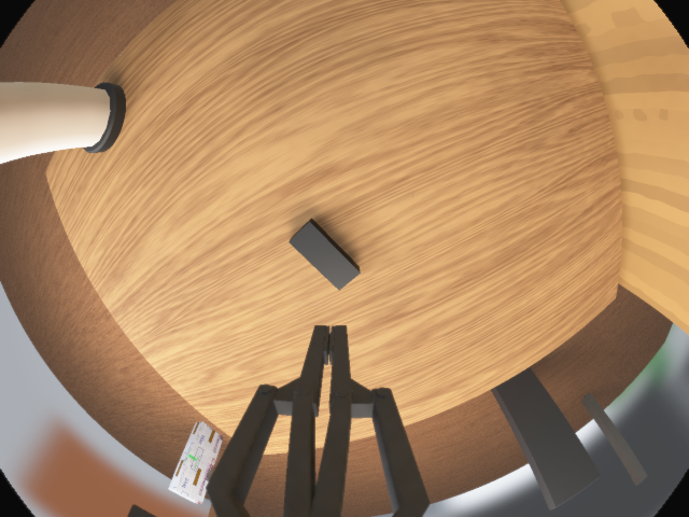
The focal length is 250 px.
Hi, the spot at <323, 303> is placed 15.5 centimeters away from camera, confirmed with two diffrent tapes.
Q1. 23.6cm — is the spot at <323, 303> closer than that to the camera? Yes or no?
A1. Yes.

